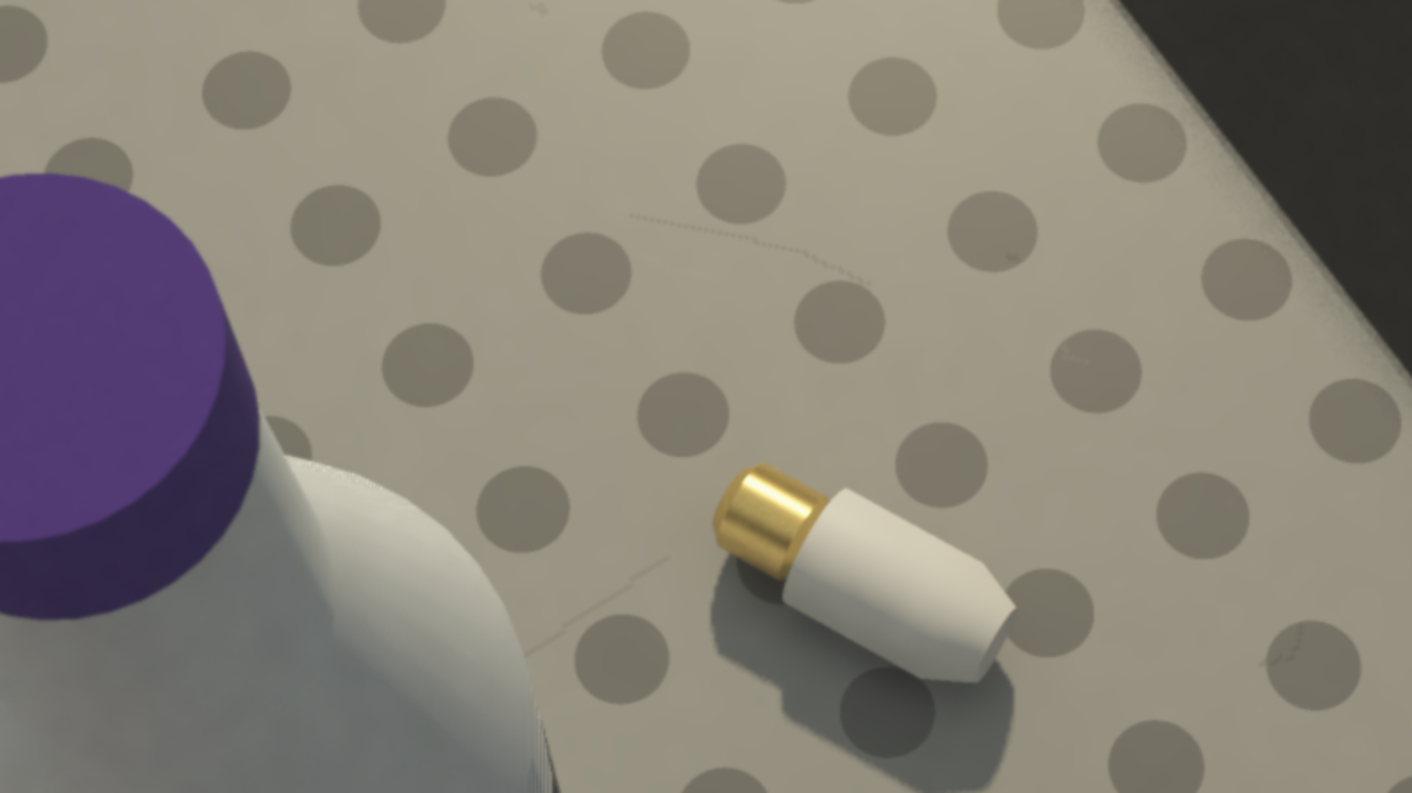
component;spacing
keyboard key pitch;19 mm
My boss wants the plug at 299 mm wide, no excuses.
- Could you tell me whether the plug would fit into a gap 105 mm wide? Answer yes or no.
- Yes.
